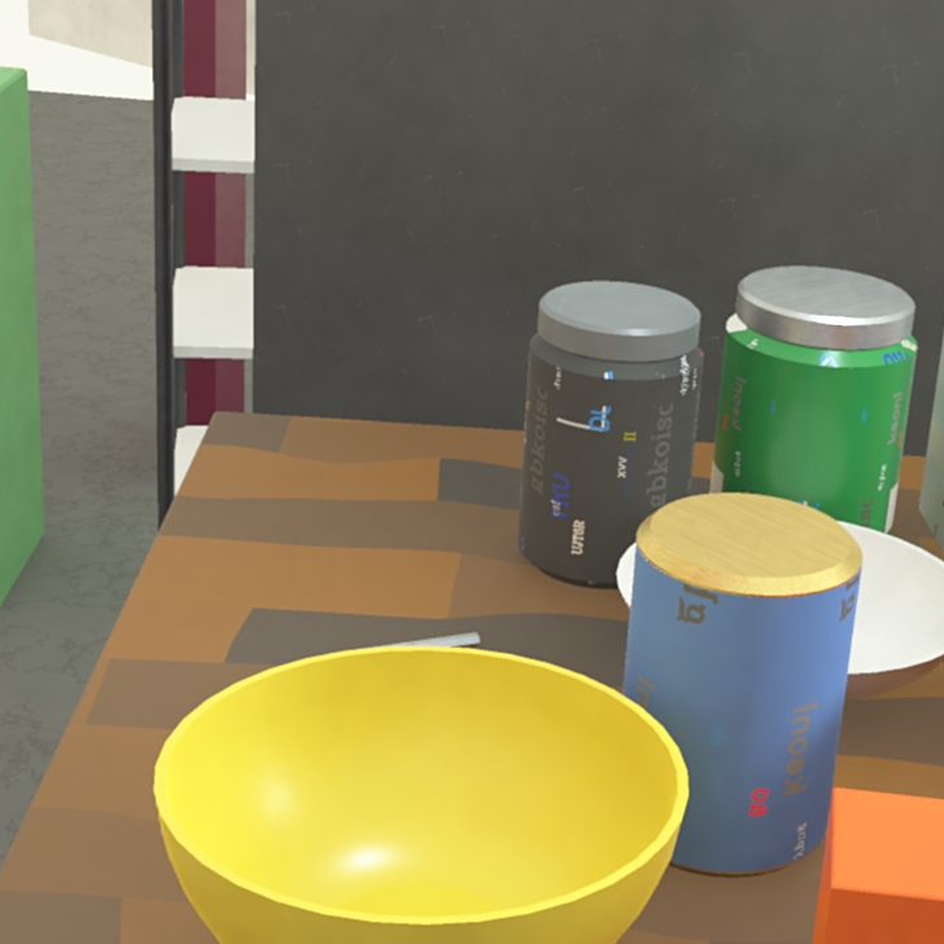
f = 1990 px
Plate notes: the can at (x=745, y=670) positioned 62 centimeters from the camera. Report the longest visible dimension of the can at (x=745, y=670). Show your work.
Depth ≈ 62.0 cm (given)
Edge pixels: (721, 875), (754, 494)
Apparent size = √((754 - 721)² + (875 - 494)²) = 382 px
Physical size = depth × apparent size / focal length = 62.0 × 382 / 1990 = 11.9 cm
